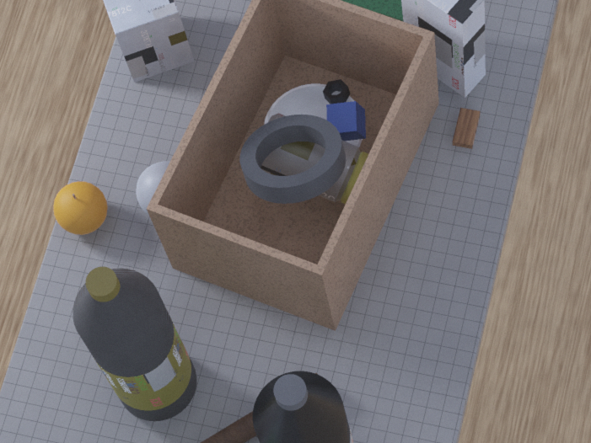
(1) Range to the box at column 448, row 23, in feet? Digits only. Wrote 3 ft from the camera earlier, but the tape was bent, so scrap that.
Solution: 6.6
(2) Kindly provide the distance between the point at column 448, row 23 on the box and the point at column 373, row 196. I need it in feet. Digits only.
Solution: 0.7
